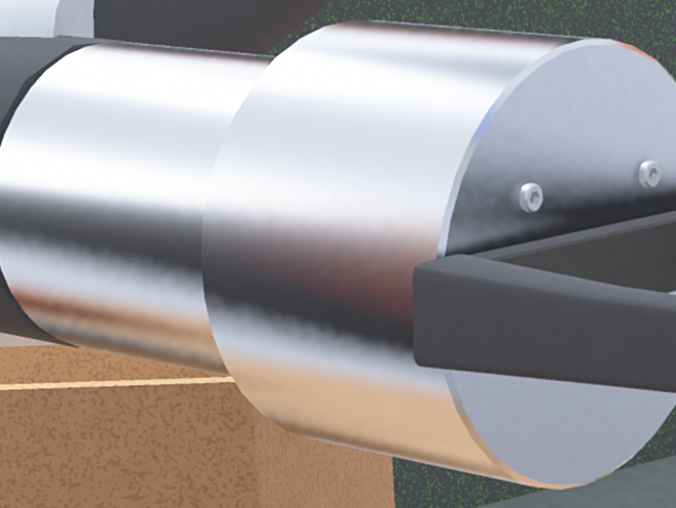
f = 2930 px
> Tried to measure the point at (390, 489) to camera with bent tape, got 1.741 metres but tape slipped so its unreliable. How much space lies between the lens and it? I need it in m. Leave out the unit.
1.255
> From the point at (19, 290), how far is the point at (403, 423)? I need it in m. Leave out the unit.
0.109
